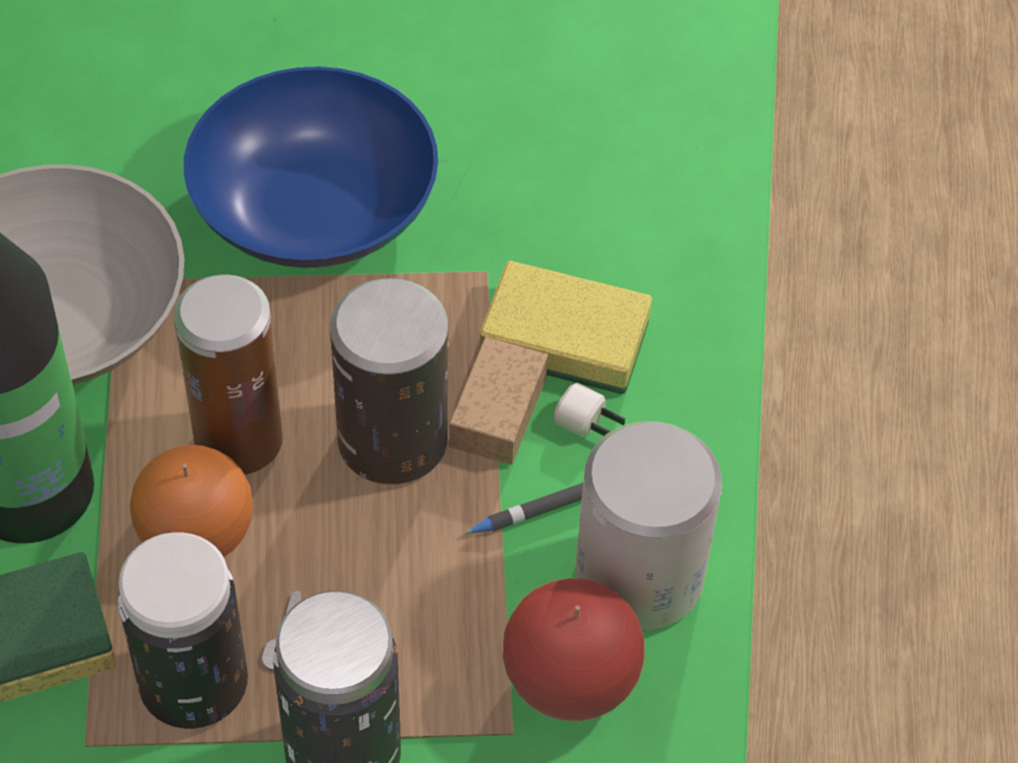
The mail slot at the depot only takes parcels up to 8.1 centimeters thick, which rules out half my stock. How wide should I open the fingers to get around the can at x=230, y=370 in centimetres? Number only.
5.2
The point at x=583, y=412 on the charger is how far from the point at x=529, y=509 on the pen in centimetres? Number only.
7.1
